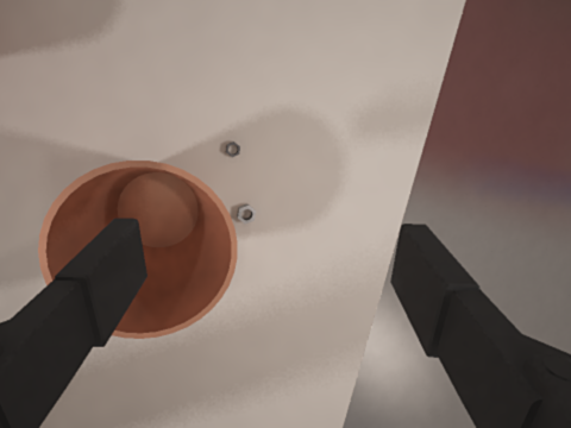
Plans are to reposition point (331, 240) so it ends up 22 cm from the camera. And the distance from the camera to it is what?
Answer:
About 29.1 cm.
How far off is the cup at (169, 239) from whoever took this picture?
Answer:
It's 24.9 cm away.
